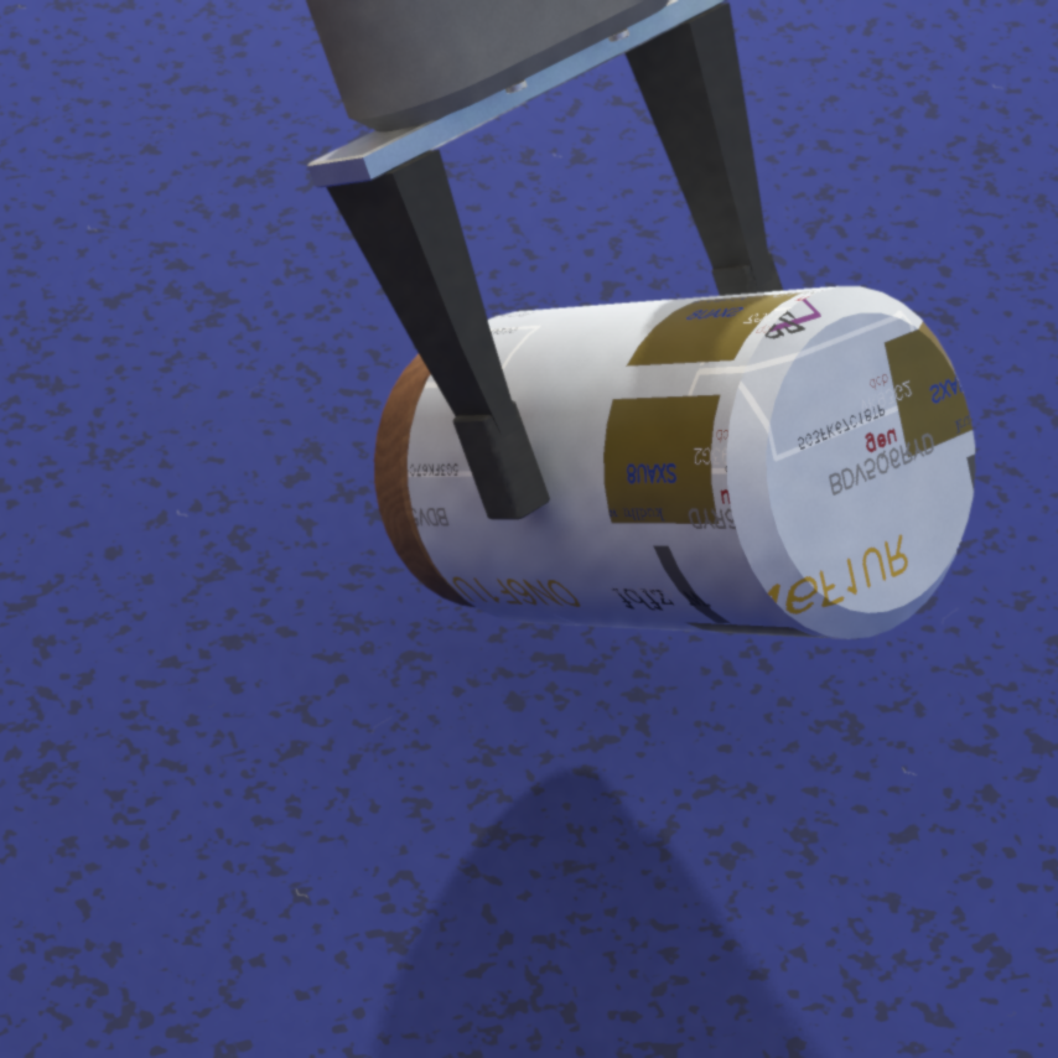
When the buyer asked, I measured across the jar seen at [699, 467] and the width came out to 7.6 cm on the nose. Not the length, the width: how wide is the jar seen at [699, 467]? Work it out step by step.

True size: about 7.6 cm, as given
Answer: 7.6 cm
